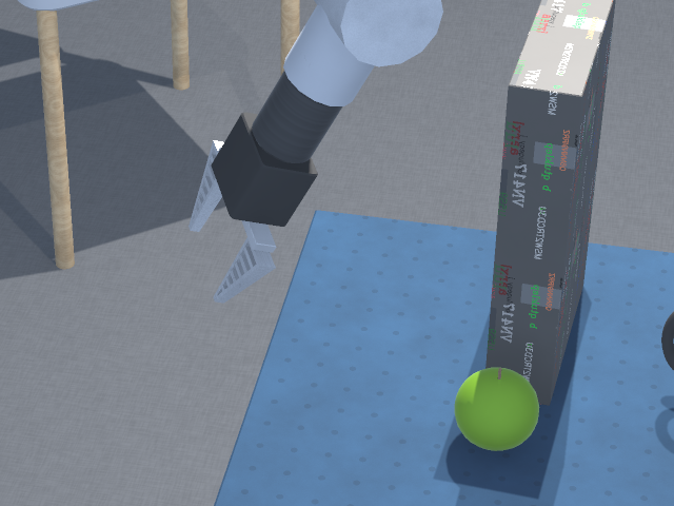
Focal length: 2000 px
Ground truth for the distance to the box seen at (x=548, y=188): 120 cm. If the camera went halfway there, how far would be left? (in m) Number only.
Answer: 0.6
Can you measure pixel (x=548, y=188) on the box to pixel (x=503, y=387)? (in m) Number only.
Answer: 0.13
